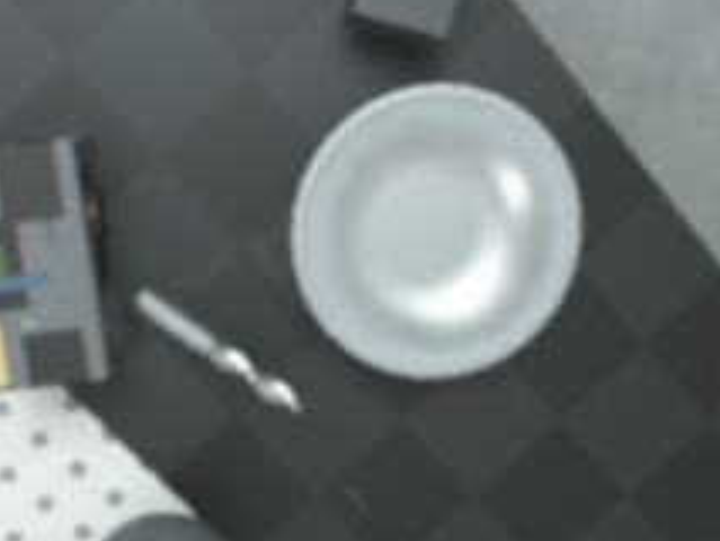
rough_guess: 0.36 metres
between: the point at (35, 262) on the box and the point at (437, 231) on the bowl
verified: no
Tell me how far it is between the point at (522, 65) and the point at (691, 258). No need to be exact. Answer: 0.12 metres
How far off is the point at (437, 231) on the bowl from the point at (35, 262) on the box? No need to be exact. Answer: 0.17 metres
